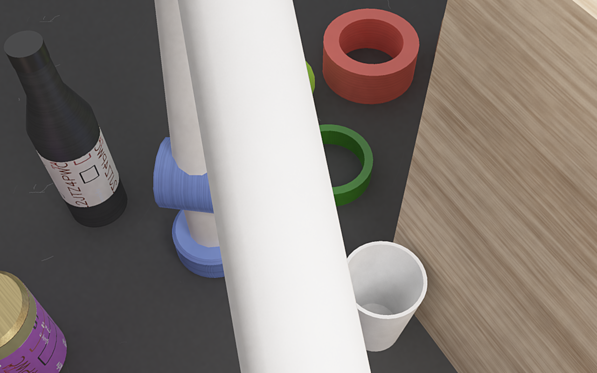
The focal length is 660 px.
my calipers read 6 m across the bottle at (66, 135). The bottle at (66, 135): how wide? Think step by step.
6 m can't be right, so I'll go by the picture.
Distance from the camera ≈ 58.7 cm
Edge pixels: (33, 144), (92, 112)
Apparent span = sqrt((92 - 33)^2 + (144 - 112)^2) = 67 px
Real span = distance from the camera * apparent span / focal length = 58.7 * 67 / 660 = 6.0 cm
